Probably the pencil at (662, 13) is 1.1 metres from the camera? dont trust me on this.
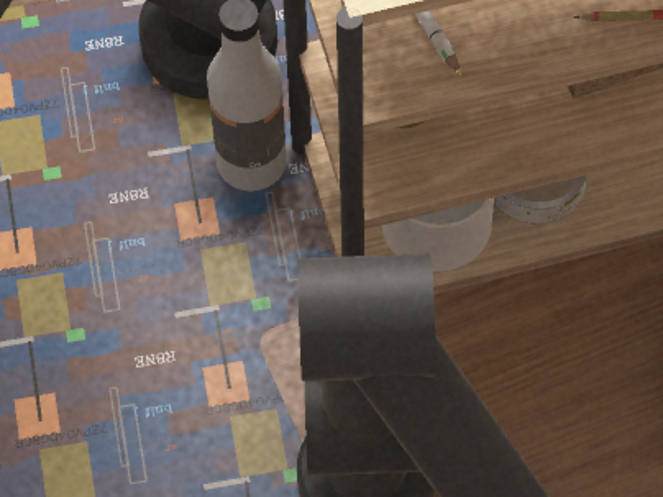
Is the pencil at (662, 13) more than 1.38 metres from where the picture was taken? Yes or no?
yes
